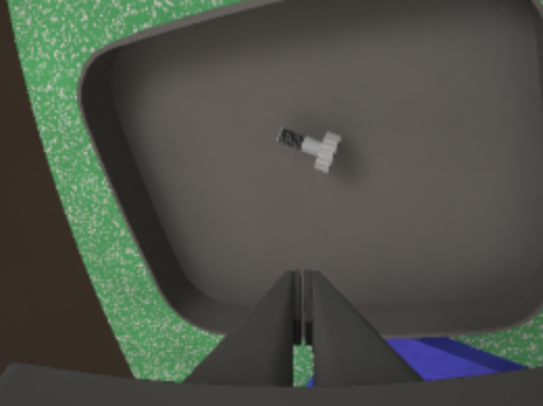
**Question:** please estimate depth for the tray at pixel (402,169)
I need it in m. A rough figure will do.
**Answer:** 0.23 meters

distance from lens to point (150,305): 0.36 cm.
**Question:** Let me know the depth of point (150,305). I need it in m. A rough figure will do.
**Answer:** I think there's been a mix-up: it looks like 0.36 meters, not 0.36 cm.

